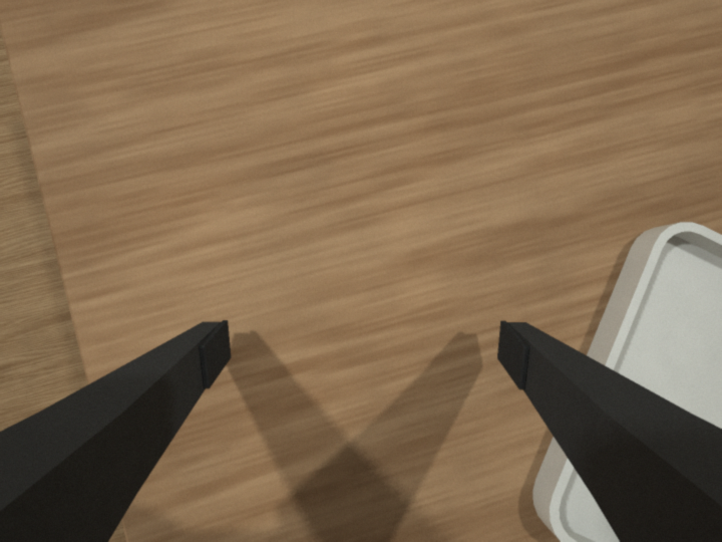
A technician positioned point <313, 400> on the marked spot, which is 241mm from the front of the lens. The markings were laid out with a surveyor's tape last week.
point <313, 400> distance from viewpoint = 241mm
